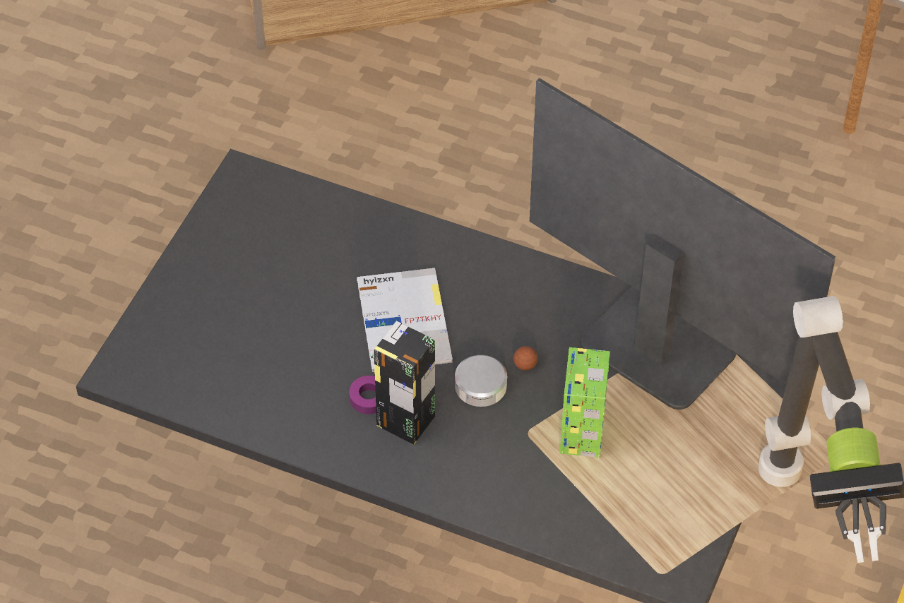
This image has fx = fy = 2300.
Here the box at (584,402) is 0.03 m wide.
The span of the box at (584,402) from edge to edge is 0.03 m.
